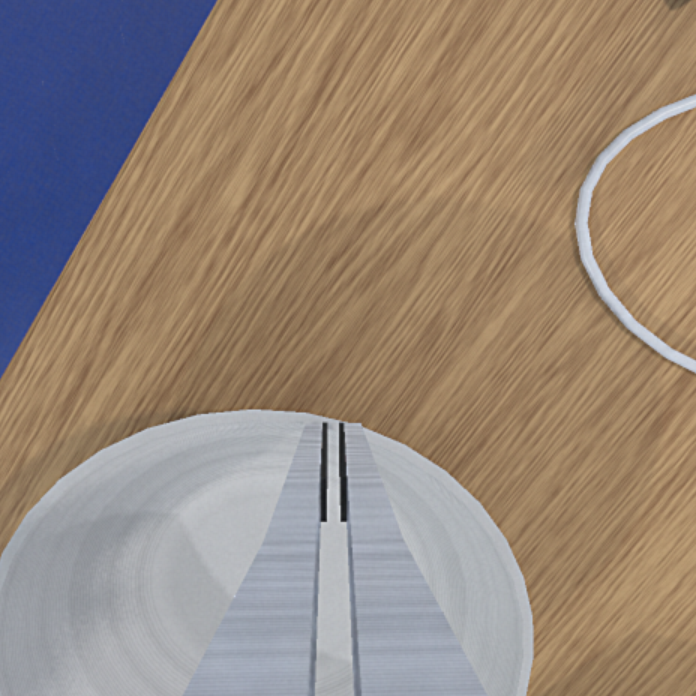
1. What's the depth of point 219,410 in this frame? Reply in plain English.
Around 0.186 metres.
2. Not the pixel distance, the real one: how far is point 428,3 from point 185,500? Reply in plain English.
~0.17 metres
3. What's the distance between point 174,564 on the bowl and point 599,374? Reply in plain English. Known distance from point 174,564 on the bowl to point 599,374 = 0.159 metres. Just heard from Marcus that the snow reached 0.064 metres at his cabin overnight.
It comes to 0.159 metres.
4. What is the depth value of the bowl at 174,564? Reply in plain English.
0.195 metres.
